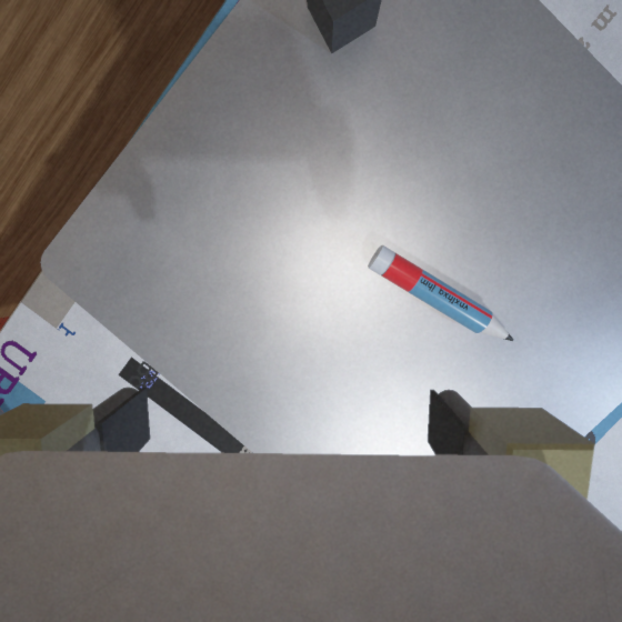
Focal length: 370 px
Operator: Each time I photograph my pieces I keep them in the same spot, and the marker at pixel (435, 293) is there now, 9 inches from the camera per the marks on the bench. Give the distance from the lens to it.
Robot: 9 inches.
